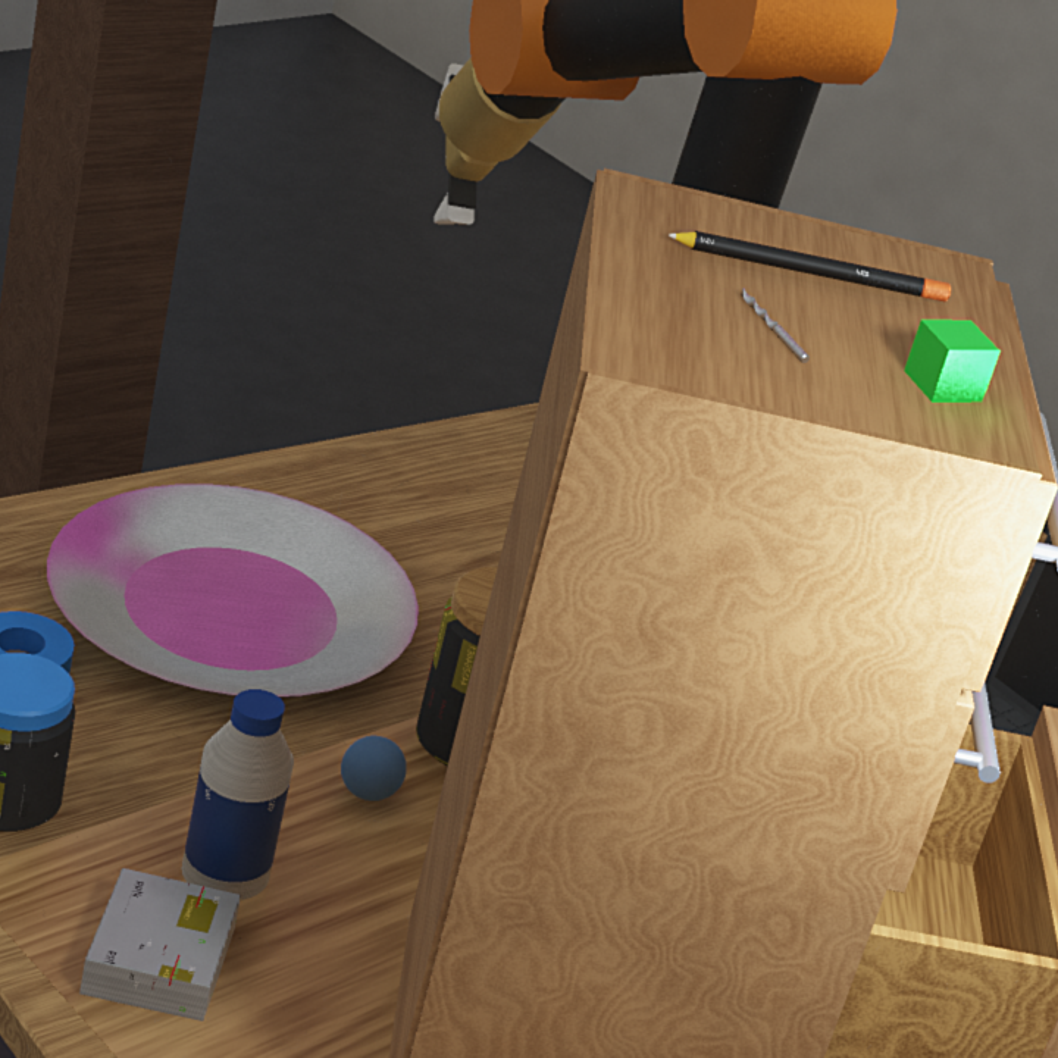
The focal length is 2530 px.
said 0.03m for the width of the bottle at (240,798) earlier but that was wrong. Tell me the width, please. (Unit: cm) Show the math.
Distance ≈ 152.2 cm
Endpoints: (197, 783), (286, 801)
Size in pixels = √((286 - 197)² + (801 - 783)²) = 91 px
Real size = distance × size in pixels / focal length = 152.2 × 91 / 2530 = 5.5 cm
